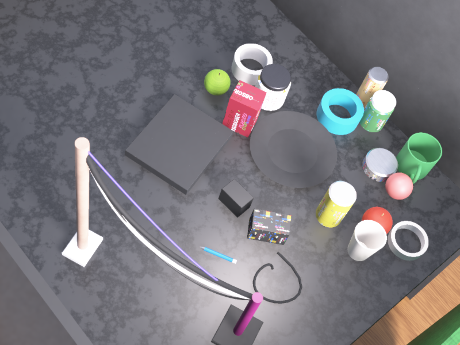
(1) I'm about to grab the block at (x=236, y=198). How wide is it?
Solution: 7 centimeters
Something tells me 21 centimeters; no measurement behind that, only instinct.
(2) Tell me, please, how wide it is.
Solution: 7 centimeters
